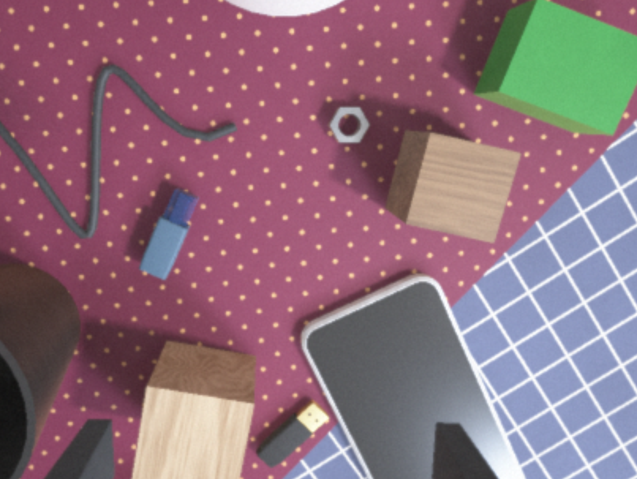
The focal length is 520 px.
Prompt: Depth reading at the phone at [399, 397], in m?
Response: 0.279 meters

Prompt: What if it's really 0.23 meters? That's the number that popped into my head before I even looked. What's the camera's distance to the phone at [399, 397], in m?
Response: 0.279 meters

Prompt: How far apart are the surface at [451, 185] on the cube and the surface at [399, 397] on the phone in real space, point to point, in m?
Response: 0.119 meters

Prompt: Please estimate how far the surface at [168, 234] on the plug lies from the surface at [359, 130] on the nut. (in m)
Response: 0.103 meters

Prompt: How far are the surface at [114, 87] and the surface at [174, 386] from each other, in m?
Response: 0.141 meters

